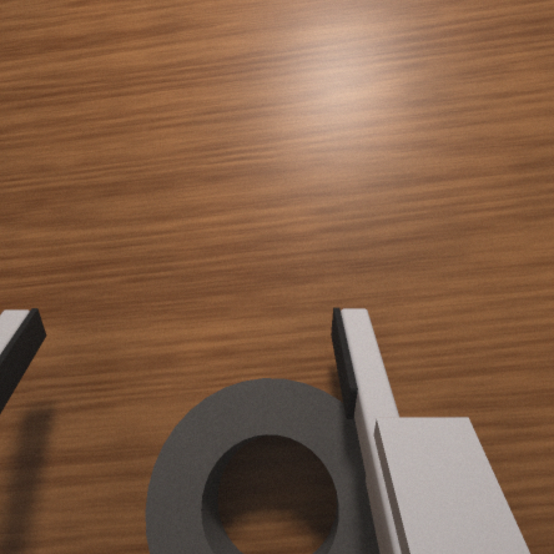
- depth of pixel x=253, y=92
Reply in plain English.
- The distance from the camera to pixel x=253, y=92 is 17.2 cm.
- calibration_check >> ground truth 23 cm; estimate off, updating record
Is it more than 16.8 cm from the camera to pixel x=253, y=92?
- Yes.
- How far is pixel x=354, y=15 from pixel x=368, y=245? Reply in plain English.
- The 3D distance between pixel x=354, y=15 and pixel x=368, y=245 comes to 12.3 cm.
